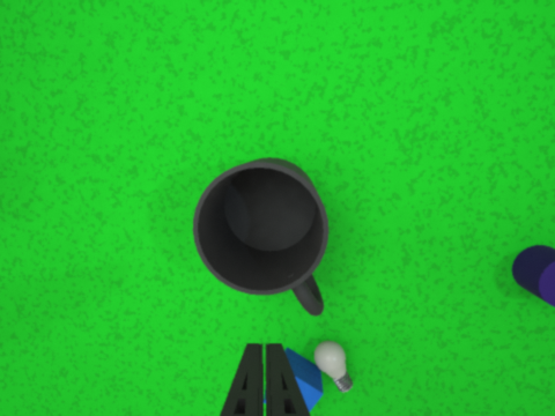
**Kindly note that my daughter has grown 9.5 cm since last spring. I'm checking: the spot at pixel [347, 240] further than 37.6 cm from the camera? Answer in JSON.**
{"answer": false}

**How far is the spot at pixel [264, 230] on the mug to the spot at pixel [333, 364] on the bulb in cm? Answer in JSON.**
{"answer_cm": 11.9}

